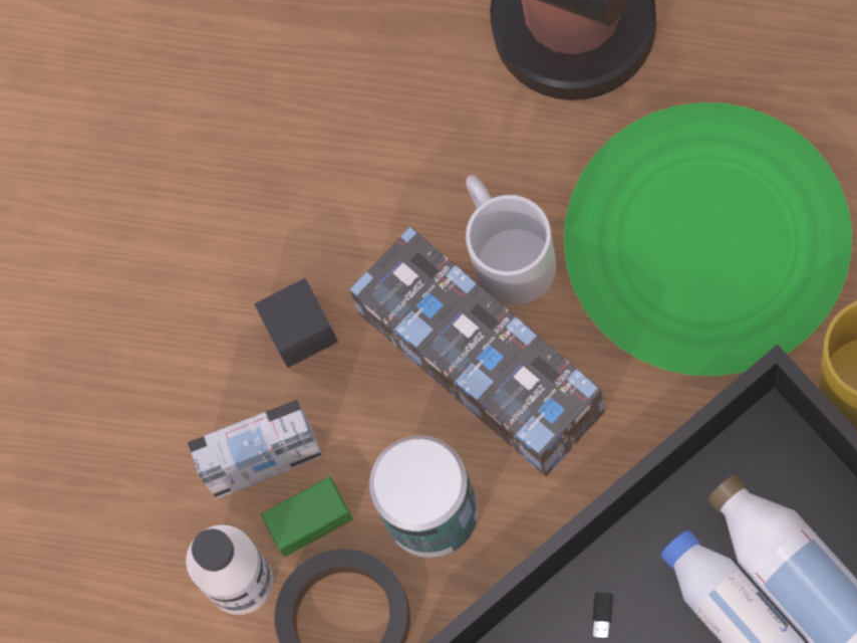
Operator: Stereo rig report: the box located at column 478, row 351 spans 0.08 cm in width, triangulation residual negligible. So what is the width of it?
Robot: I think there's been a mix-up: it looks like 0.08 metres, not 0.08 cm.
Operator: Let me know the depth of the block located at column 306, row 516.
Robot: About 2.07 metres
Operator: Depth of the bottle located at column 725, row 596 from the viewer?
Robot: About 2.03 metres
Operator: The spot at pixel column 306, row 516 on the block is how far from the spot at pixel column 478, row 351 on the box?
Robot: About 0.19 metres
